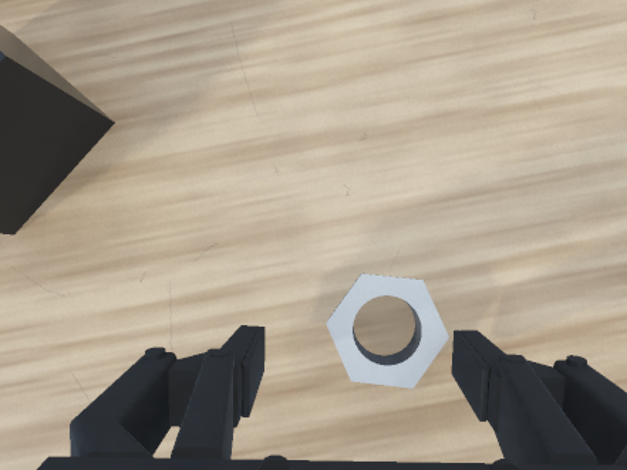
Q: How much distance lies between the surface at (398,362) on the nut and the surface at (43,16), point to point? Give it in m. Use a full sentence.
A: The straight-line distance between the surface at (398,362) on the nut and the surface at (43,16) is 0.177m.
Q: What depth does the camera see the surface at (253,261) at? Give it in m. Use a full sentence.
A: Along the camera's viewing axis, the surface at (253,261) is 0.164m out.
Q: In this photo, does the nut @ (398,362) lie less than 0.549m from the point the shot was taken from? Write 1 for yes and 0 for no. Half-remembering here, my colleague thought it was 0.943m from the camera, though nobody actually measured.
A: 1.
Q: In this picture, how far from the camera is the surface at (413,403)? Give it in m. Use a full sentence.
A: The surface at (413,403) sits 0.155m from the camera.
